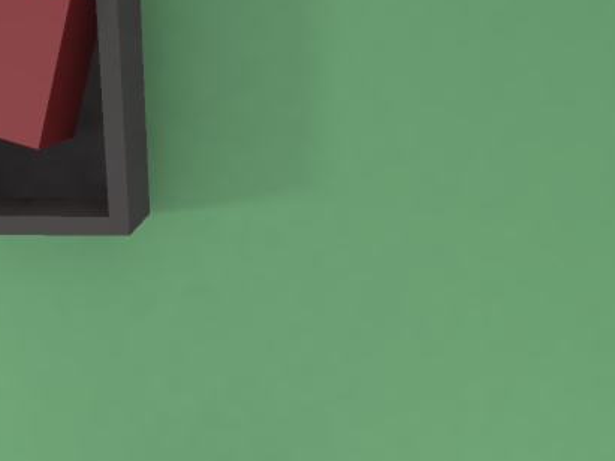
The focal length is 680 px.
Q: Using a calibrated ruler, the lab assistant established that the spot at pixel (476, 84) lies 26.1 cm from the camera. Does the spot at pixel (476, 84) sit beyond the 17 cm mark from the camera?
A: yes
